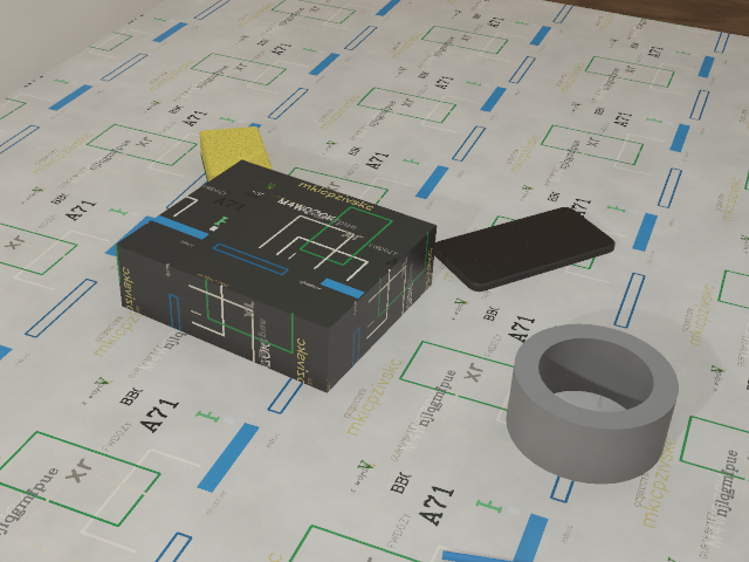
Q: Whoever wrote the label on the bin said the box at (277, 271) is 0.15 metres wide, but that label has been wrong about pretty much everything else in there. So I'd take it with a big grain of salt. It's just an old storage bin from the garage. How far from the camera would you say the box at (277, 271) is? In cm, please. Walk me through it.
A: Real size ≈ 20.1 cm
Edges: (159, 215), (400, 317)
Apparent size = √((400 − 159)² + (317 − 215)²) = 262 px
Focal length ≈ 1080 px
Distance = focal length × real size / apparent size = 1080 × 20.1 / 262 = 82.9 cm
